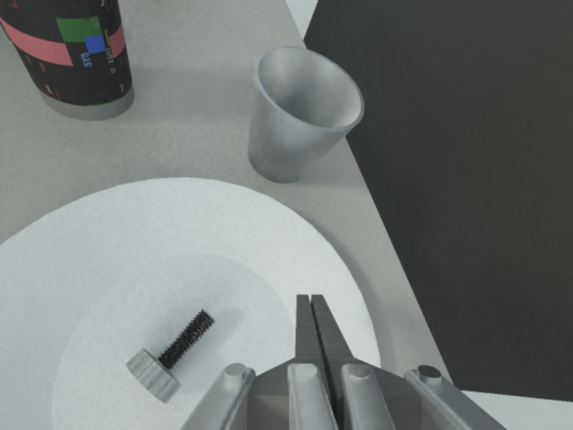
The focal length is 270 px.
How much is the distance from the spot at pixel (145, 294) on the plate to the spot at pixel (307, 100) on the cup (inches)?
~7.7 inches
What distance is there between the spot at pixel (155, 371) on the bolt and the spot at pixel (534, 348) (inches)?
~19.9 inches
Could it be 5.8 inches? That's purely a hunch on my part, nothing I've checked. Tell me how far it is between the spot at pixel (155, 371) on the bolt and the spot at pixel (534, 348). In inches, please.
~19.9 inches
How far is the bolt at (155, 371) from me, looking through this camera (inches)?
~5.1 inches
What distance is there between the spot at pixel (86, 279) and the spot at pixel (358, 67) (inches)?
~27.9 inches
